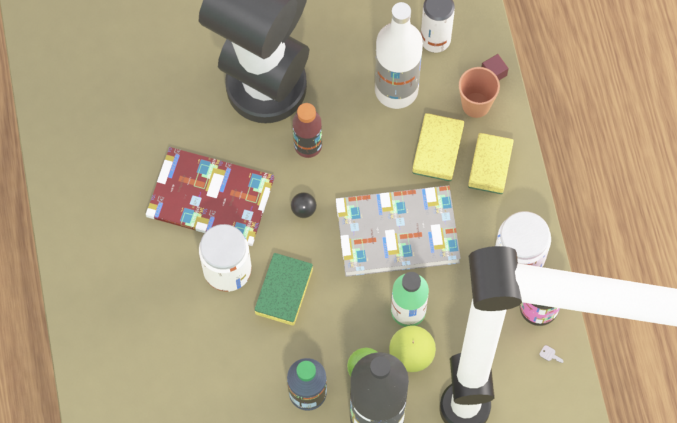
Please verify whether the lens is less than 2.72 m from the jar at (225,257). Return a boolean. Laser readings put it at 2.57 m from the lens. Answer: true
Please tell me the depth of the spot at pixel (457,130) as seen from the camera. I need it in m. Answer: 2.72
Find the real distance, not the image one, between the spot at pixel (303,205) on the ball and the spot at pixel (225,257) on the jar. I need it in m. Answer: 0.16
